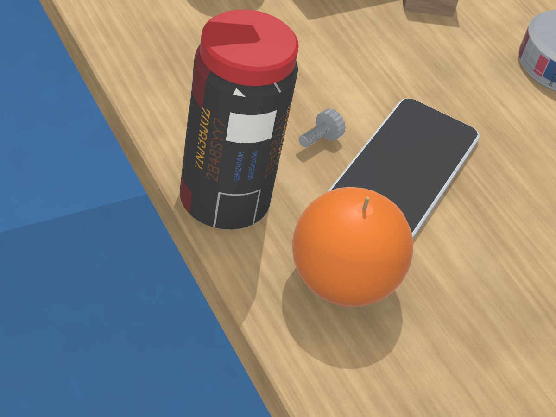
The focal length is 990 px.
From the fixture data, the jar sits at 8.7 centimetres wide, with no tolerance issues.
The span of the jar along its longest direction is 20.9 centimetres.
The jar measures 8.7 centimetres across.
